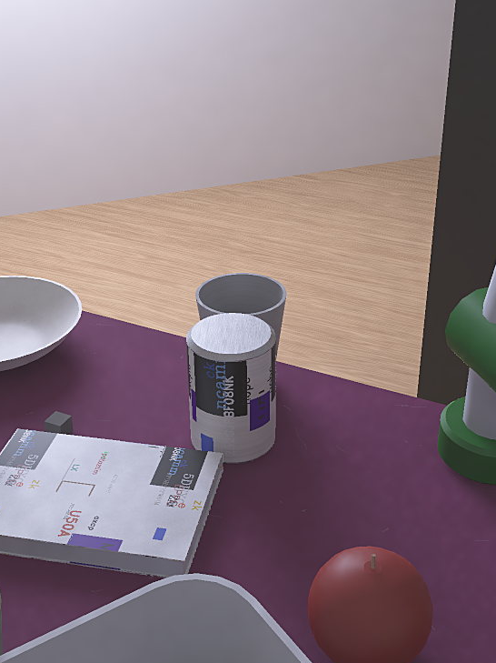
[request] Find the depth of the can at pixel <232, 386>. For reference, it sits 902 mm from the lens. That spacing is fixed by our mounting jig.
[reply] 902 mm.
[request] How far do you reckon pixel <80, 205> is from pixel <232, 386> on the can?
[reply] 3789 mm.
